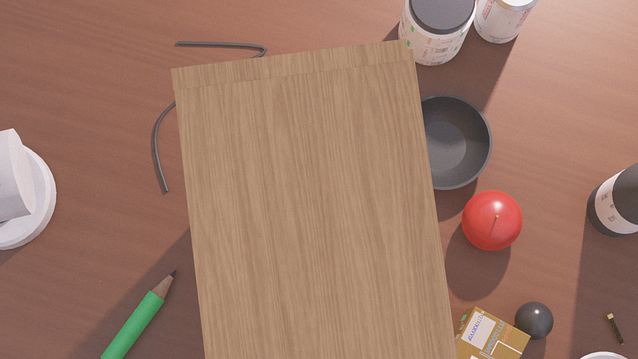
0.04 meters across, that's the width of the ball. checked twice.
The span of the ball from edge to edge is 0.04 meters.
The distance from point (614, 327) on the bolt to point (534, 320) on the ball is 0.1 meters.
